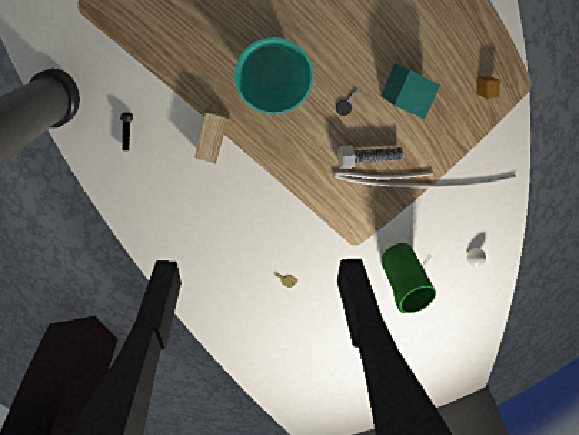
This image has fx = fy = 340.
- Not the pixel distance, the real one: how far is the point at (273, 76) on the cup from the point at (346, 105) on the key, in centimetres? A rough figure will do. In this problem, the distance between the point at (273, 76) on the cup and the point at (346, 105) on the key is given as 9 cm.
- 9 cm.
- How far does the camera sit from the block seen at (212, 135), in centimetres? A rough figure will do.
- Roughly 35 cm.
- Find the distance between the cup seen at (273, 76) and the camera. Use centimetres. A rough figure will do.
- Roughly 34 cm.
